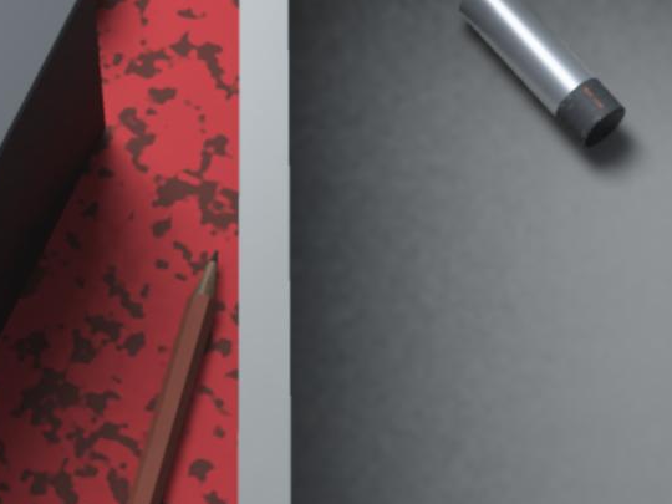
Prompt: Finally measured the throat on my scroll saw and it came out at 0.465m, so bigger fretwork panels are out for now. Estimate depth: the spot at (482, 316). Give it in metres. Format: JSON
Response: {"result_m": 0.68}

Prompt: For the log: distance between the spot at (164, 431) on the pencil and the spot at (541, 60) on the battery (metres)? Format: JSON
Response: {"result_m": 0.136}

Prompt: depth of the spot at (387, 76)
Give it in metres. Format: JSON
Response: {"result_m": 0.709}

